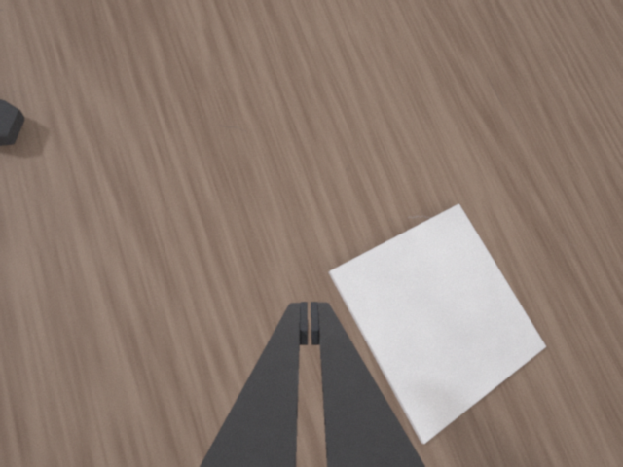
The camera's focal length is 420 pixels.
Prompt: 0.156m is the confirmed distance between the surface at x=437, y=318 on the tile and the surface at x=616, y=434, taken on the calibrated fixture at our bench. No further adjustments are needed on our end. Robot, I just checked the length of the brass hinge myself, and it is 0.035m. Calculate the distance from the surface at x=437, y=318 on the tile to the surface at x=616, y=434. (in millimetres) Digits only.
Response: 156

